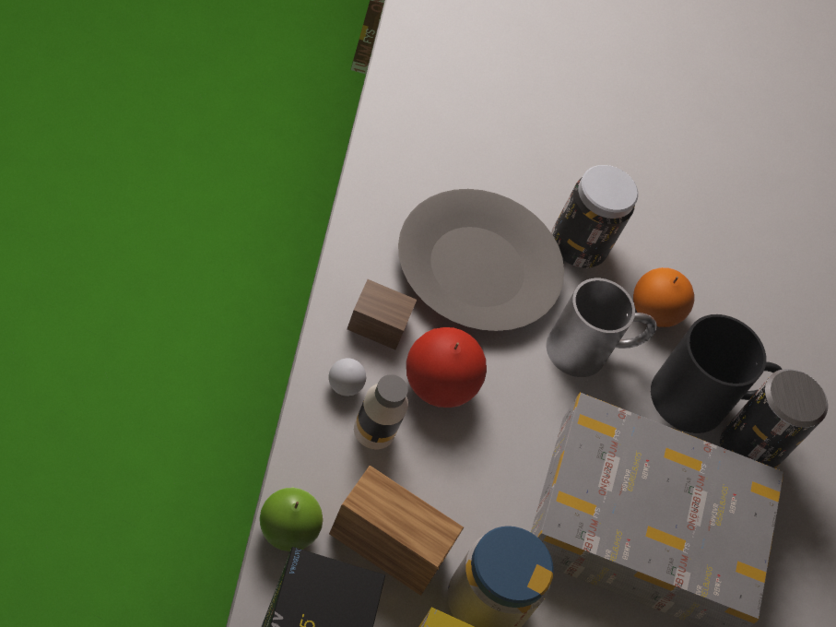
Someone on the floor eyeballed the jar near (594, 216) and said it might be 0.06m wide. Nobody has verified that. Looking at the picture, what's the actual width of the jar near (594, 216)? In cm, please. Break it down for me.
Distance from the camera ≈ 156.0 cm
Edge pixels: (567, 201), (621, 231)
Apparent size = √((621 − 567)² + (231 − 201)²) = 62 px
Focal length ≈ 1440 px
True size = distance from the camera × apparent size ÷ focal length = 156.0 × 62 ÷ 1440 = 6.7 cm
